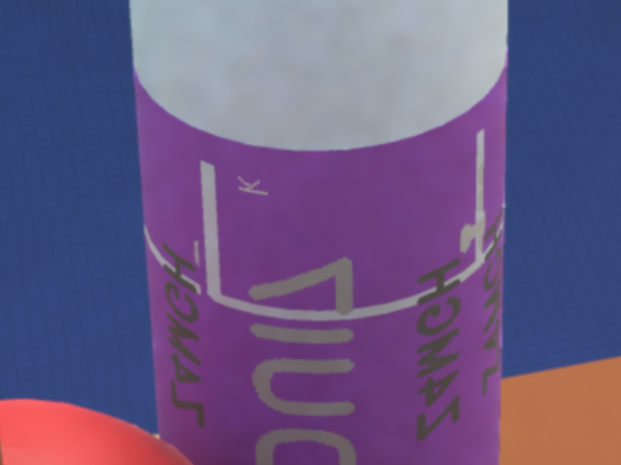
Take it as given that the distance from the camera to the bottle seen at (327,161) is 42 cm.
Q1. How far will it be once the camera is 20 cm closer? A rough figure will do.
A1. 22 cm

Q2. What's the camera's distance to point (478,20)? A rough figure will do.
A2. about 42 cm

